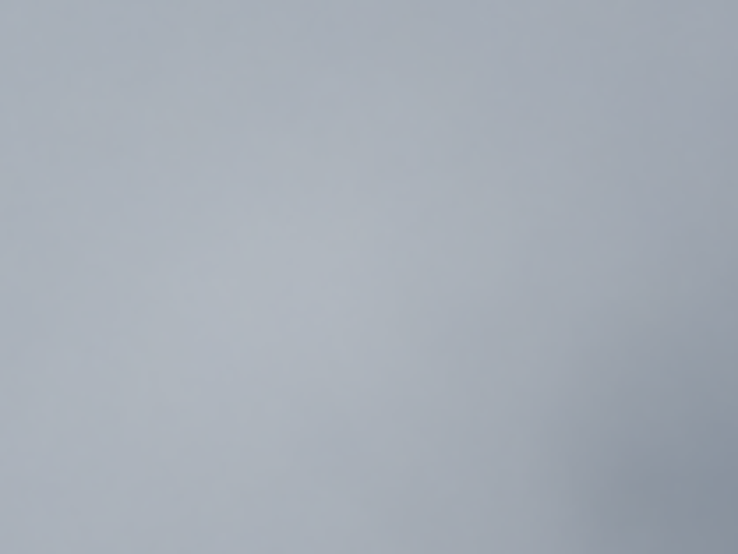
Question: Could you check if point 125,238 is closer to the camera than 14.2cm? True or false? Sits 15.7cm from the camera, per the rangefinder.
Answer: false

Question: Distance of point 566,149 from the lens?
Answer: 12.3cm

